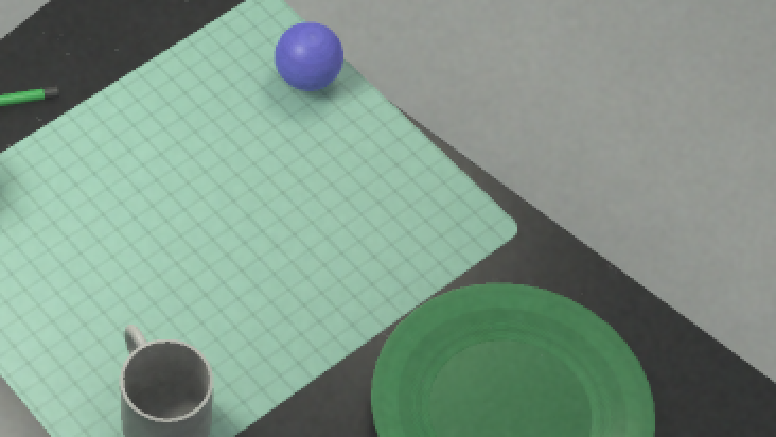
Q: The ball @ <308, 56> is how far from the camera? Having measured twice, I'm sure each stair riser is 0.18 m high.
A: 1.95 m
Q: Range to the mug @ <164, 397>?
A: 1.81 m
